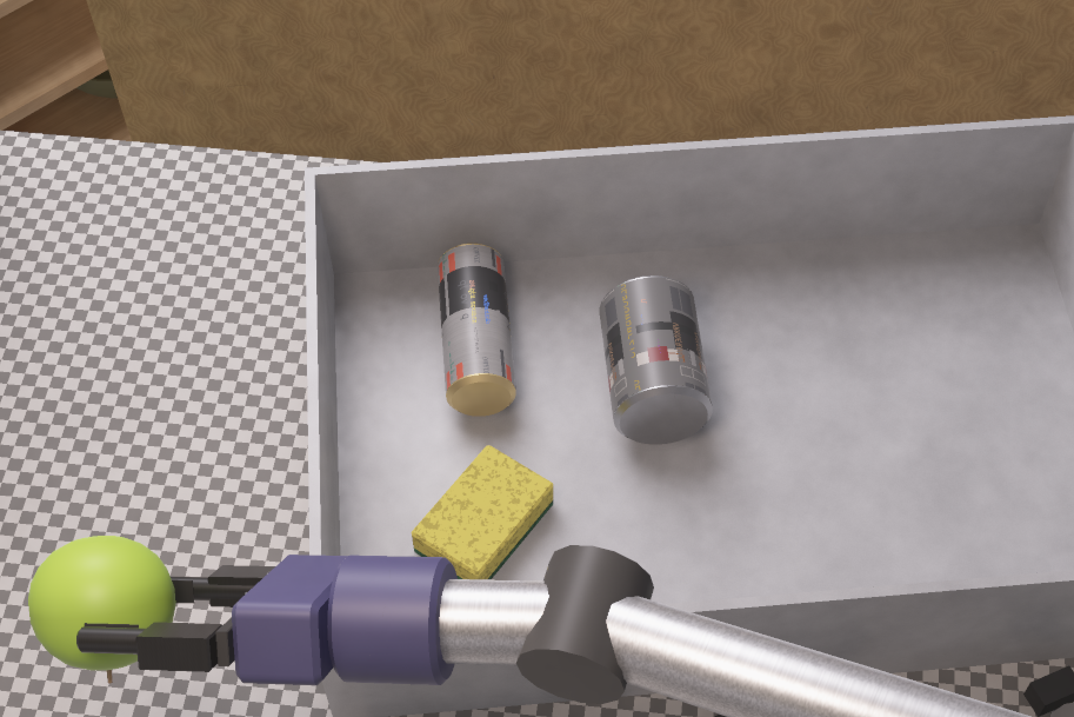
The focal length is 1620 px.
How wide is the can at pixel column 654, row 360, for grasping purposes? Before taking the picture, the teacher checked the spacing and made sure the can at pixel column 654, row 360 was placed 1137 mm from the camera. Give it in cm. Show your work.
Depth ≈ 113.7 cm (your figure)
Edge pixels: (607, 367), (703, 351)
Span in the image = √((703 − 607)² + (367 − 351)²) = 97 px
True span = depth × span in the image ÷ focal length = 113.7 × 97 ÷ 1620 = 6.8 cm
